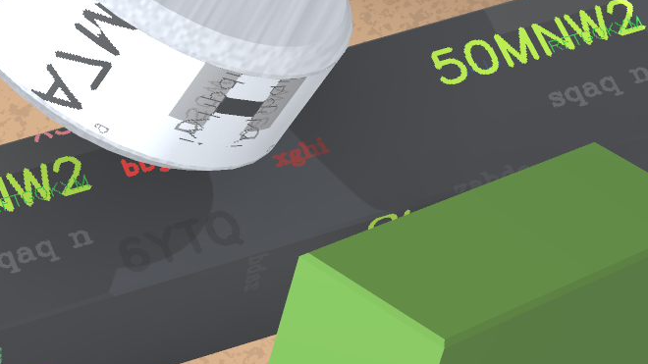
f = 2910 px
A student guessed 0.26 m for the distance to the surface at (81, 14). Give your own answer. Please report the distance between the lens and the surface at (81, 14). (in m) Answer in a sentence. The camera is separated from the surface at (81, 14) by 0.56 m.
